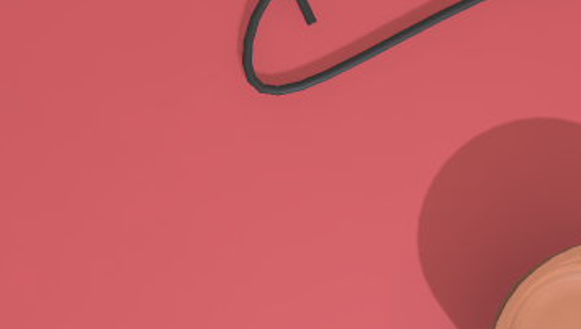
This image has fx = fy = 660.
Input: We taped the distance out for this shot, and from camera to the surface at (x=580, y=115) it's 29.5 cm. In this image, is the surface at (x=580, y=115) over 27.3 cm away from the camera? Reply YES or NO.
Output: YES
